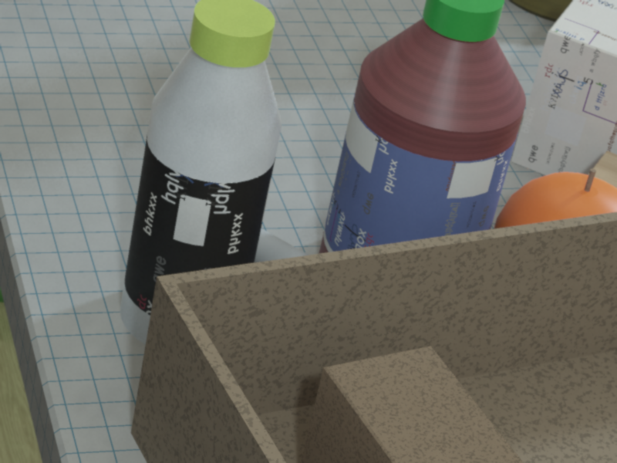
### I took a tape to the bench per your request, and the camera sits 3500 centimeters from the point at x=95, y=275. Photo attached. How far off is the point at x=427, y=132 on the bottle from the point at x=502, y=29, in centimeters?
29.1 centimeters

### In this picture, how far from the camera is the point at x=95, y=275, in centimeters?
3500 centimeters can't be right. It looks like about 81.9 centimeters.

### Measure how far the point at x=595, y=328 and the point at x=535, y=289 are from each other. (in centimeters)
4.6 centimeters

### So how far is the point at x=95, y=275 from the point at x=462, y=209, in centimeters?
15.4 centimeters

